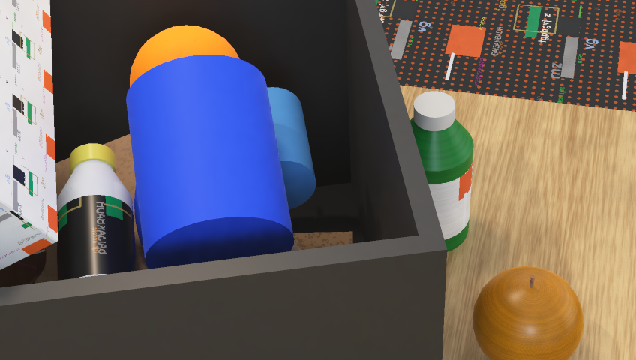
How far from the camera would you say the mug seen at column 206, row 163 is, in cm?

About 71.5 centimetres from the camera.

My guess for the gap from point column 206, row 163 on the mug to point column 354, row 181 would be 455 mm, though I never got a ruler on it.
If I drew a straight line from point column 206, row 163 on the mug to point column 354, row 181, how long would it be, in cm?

roughly 30.5 centimetres

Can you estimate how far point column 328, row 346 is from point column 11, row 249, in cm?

Around 18.6 centimetres, point to point.

